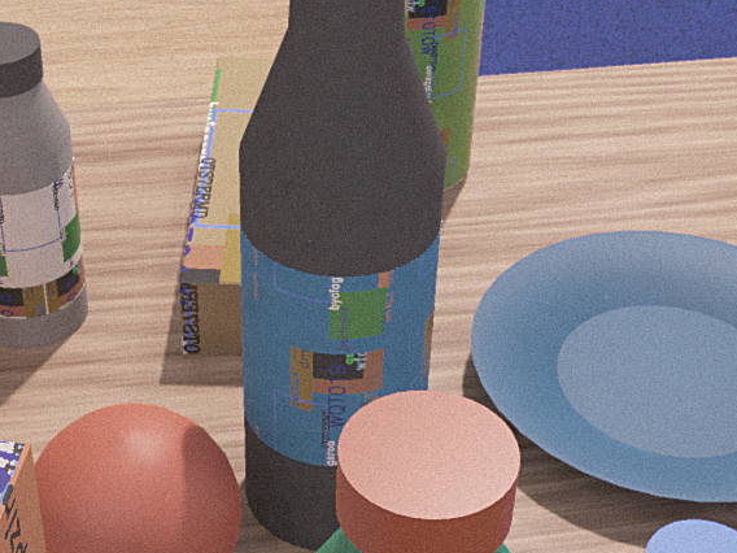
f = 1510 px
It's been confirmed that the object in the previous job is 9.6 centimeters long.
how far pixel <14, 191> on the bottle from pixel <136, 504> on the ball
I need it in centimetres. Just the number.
14.8

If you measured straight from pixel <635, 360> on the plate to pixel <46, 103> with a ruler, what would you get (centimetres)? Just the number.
23.7

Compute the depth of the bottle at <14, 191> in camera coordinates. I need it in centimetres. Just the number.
52.9

